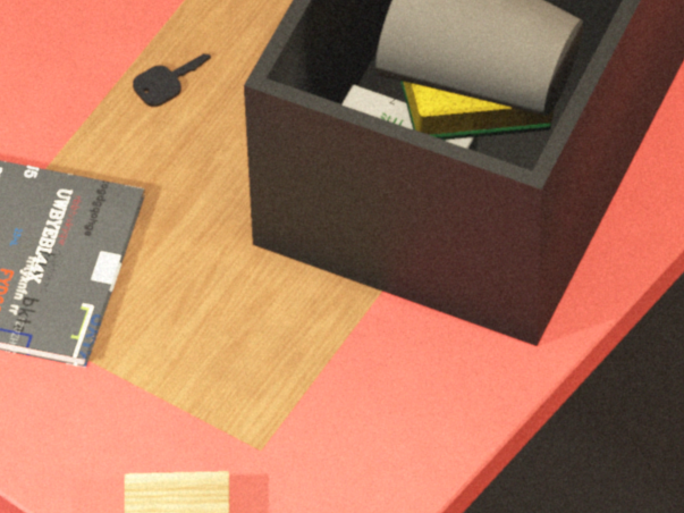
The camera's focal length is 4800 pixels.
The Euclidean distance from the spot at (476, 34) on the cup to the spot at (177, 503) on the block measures 0.34 meters.
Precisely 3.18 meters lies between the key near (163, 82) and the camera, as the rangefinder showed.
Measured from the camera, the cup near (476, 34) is 2.97 meters away.
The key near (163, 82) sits 3.18 meters from the camera.
